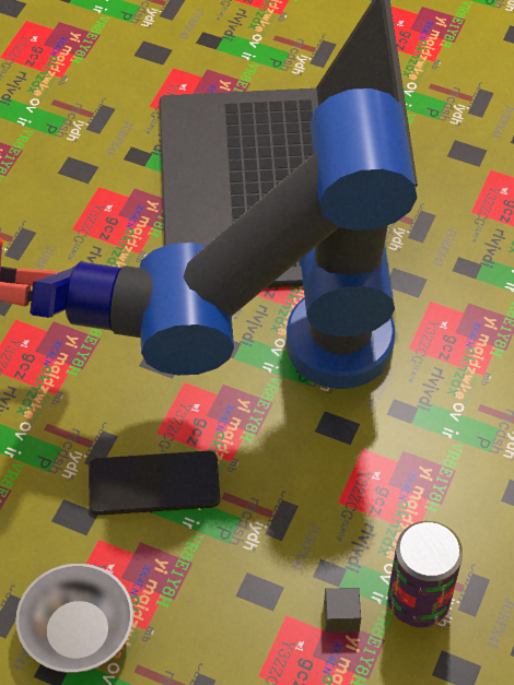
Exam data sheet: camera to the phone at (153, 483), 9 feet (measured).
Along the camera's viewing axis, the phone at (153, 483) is 9 feet out.
